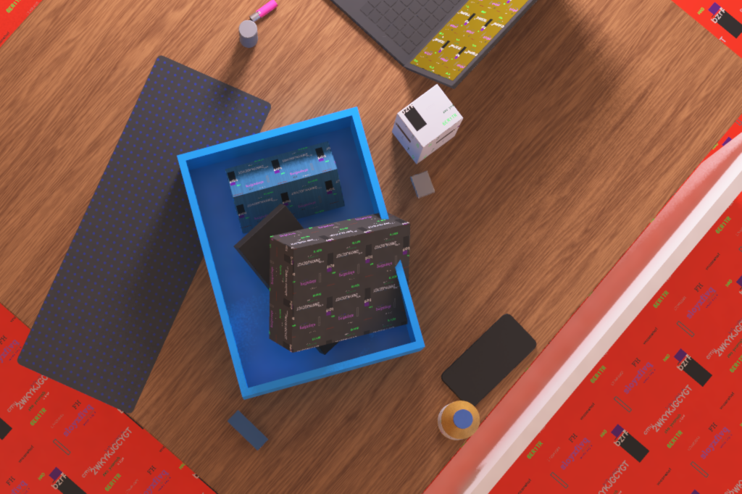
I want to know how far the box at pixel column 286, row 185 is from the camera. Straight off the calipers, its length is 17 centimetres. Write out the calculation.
Real size ≈ 17.0 cm (as stated)
Endpoints: (233, 201), (337, 173)
Apparent size = sqrt((337 - 233)^2 + (201 - 173)^2) = 108 px
Focal length ≈ 2190 px
Distance = focal length * real size / apparent size = 2190 * 17.0 / 108 = 344.7 cm
